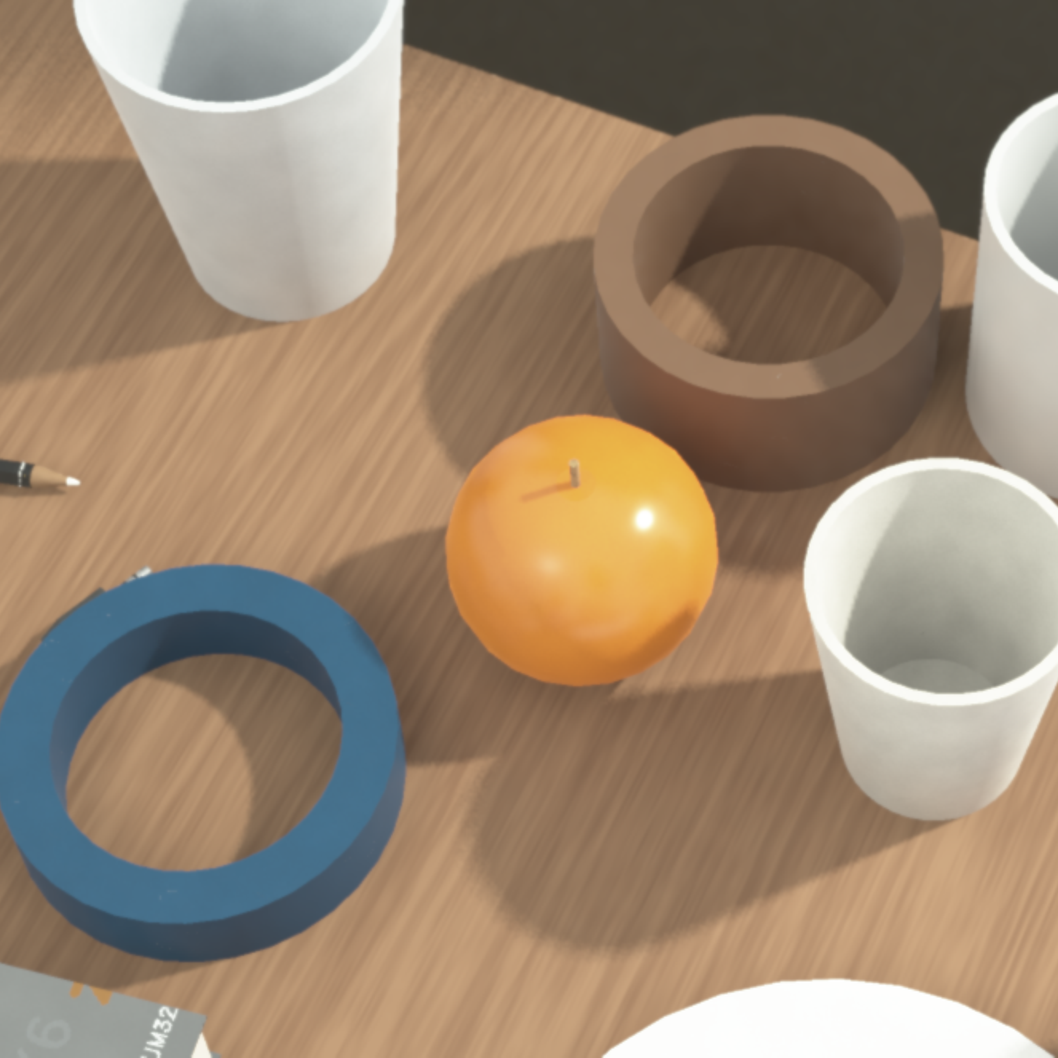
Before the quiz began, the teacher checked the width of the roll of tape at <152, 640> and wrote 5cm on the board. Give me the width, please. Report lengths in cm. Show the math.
Real span = 5.0 cm (your figure)
Answer: 5.0 cm
